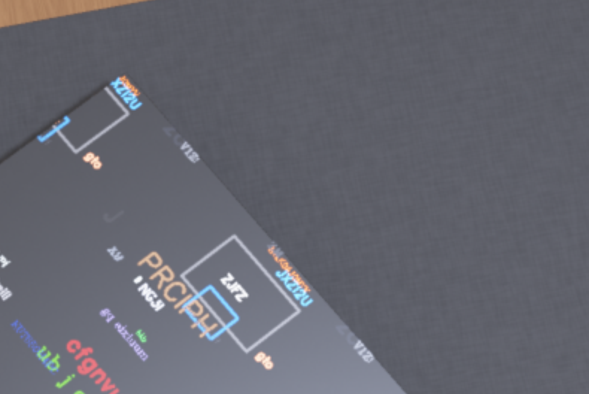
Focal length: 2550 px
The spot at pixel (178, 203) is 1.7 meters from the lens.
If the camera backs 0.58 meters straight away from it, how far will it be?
2.28 meters
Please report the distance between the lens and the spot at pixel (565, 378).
1.72 meters
